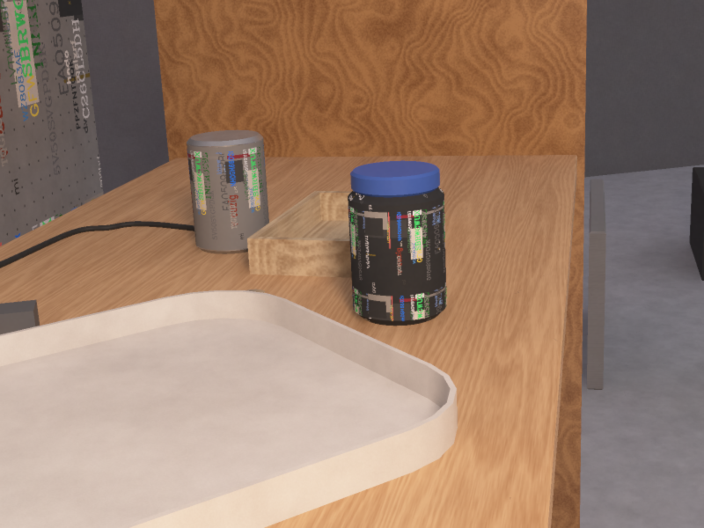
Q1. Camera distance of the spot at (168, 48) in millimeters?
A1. 1512

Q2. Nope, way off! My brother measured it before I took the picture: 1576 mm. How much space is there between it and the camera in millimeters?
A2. 1576

